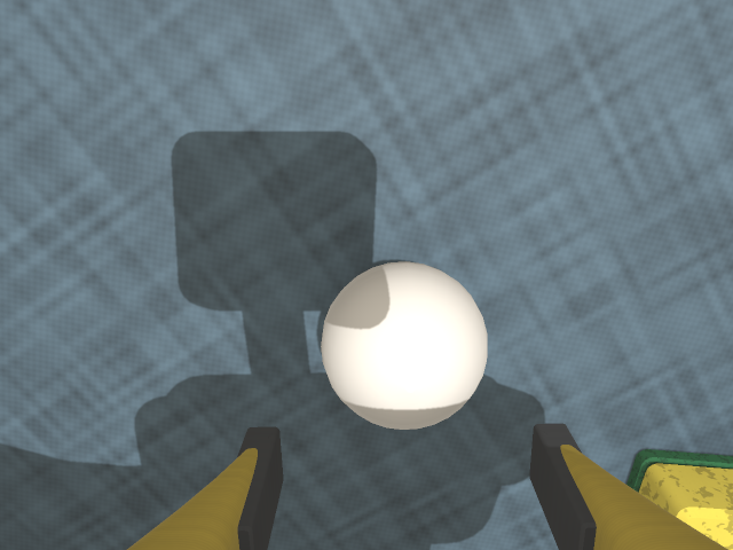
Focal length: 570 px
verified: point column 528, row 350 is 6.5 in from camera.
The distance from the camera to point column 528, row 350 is 6.5 in.
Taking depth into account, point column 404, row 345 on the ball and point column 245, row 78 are 3 in apart.
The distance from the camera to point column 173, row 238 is 6 in.
